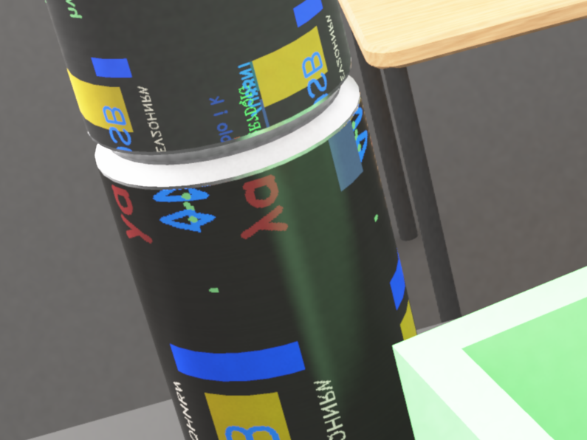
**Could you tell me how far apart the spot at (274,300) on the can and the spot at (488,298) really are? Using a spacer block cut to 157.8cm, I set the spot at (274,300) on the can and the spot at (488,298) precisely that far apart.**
157.8cm

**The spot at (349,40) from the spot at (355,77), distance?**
15.8cm

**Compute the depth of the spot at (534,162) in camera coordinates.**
219.6cm

